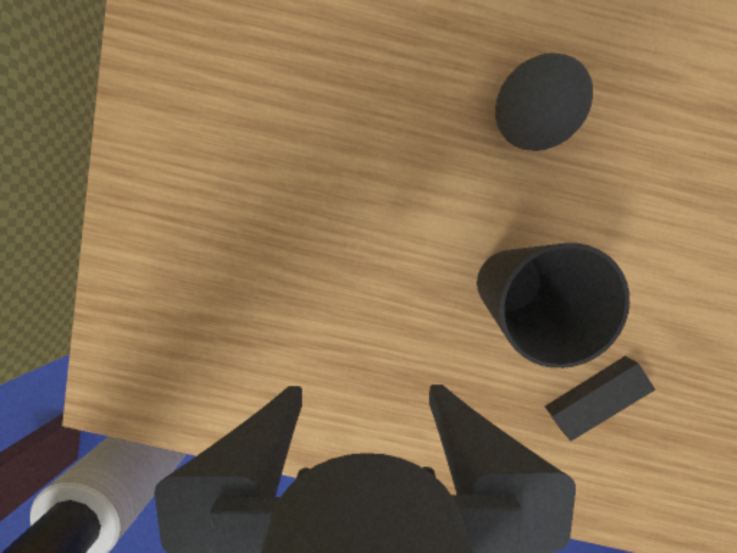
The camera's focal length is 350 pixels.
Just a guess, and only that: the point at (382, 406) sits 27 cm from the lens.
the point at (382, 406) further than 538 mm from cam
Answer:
No.
